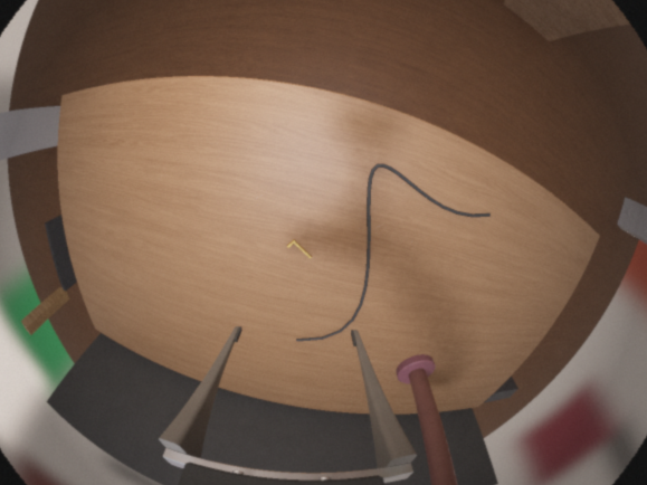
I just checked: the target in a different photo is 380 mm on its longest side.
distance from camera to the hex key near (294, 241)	339 mm.
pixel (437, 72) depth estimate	870 mm.
